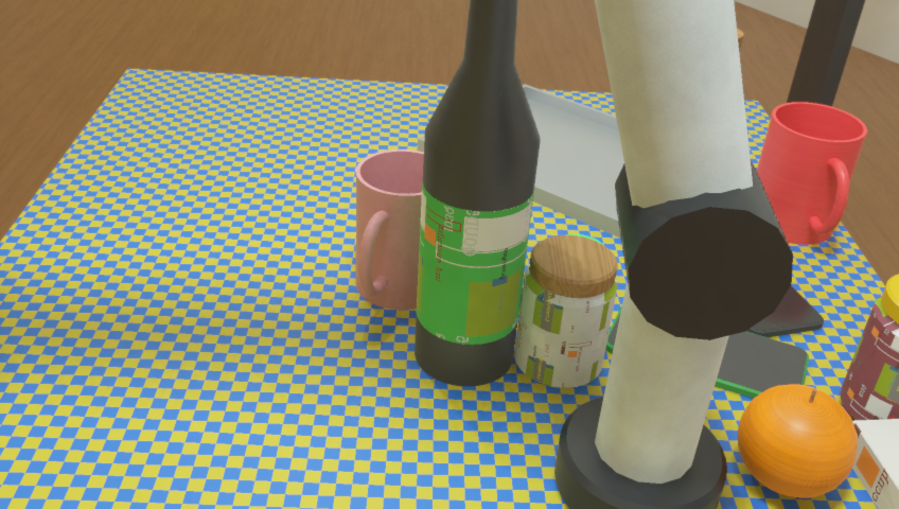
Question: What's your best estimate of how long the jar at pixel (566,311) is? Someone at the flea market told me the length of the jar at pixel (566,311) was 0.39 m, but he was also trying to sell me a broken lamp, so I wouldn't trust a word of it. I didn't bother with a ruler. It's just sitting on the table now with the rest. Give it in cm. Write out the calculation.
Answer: Distance ≈ 66.6 cm
Opposite edges: (550, 386), (579, 236)
Span in pixels = √((579 − 550)² + (386 − 236)²) = 153 px
Focal length ≈ 920 px
Real span = distance × span in pixels / focal length = 66.6 × 153 / 920 = 11.1 cm
